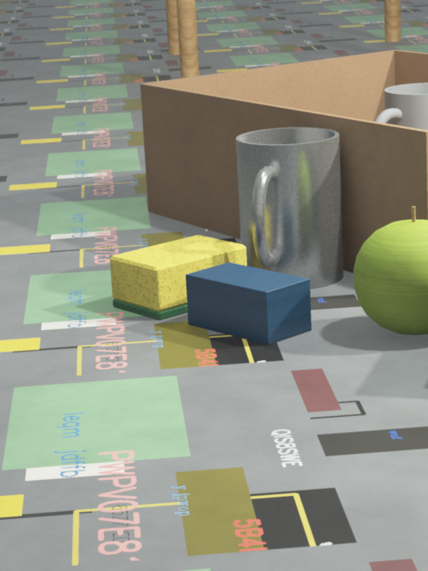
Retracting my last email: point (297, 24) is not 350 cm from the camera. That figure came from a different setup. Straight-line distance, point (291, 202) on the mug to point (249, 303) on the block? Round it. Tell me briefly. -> Just about 13 cm.
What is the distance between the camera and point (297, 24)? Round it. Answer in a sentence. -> I'd say 309 cm.
